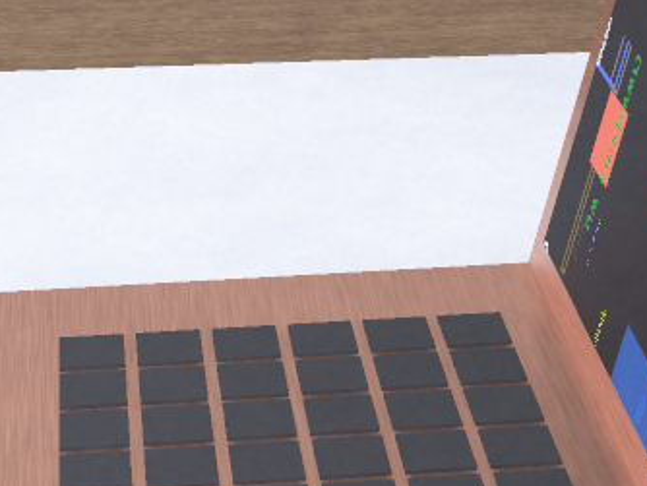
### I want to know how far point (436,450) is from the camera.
0.475 m.

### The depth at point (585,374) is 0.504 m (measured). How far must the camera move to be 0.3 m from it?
0.204 m.

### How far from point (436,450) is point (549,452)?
0.025 m.

